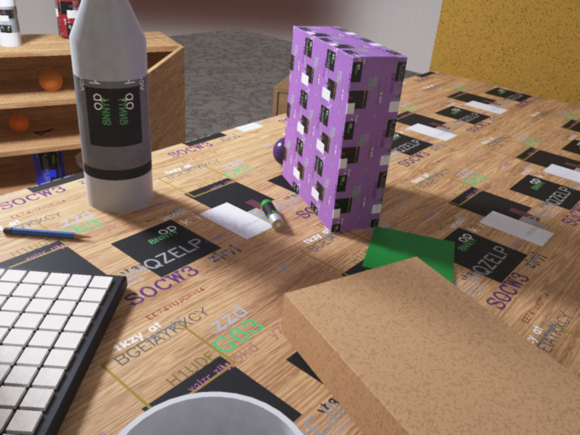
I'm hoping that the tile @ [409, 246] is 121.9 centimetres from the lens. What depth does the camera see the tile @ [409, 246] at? The tile @ [409, 246] sits about 60.6 centimetres away.
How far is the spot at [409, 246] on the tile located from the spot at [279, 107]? Just about 157 centimetres.
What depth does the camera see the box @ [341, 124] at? Maybe 57.2 centimetres.
